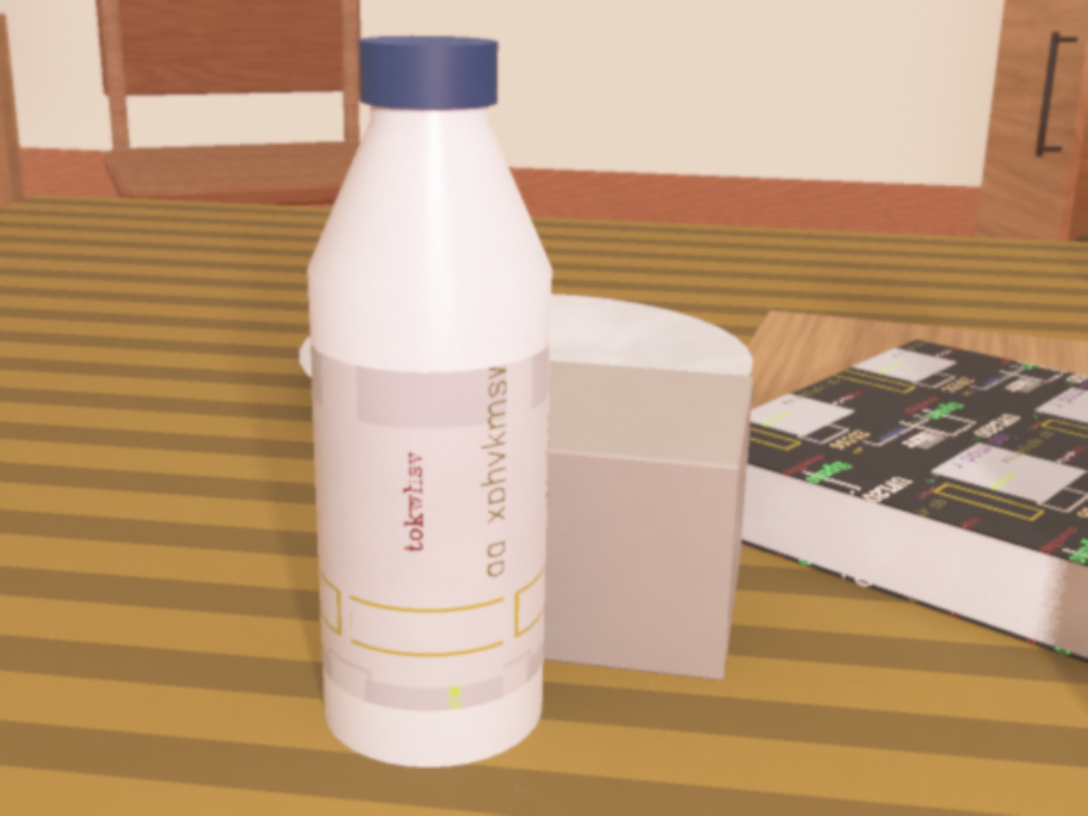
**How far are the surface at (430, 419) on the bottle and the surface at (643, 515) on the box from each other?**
~3.1 inches

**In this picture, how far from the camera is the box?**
Looks like 13.7 inches.

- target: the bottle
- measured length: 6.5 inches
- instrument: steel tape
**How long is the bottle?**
6.5 inches end to end.

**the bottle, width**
2.1 inches wide.

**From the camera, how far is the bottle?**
11.4 inches from the camera.

